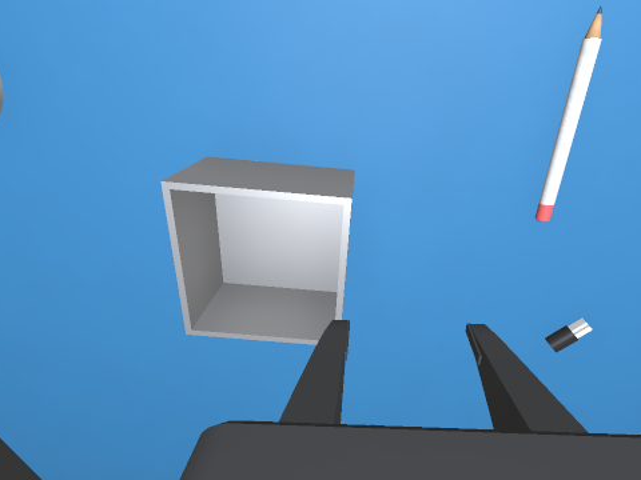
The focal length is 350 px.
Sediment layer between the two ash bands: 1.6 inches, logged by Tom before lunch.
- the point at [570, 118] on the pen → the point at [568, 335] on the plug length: 7.7 inches
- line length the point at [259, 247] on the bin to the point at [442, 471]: 9.7 inches
